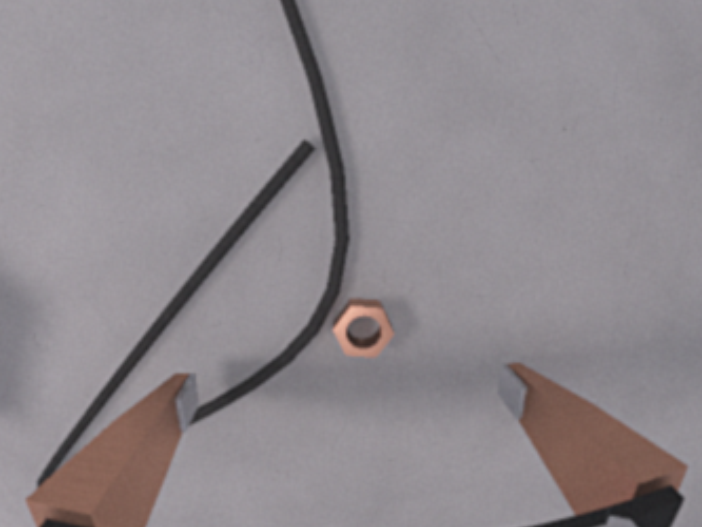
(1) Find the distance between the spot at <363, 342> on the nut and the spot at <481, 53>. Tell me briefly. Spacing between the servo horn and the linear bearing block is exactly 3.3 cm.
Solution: Just about 9.7 cm.
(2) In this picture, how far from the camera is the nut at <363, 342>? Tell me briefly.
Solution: Roughly 14.4 cm.
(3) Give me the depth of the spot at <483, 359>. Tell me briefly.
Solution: Around 15 cm.
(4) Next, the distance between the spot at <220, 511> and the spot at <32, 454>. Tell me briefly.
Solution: It's about 9.1 cm.
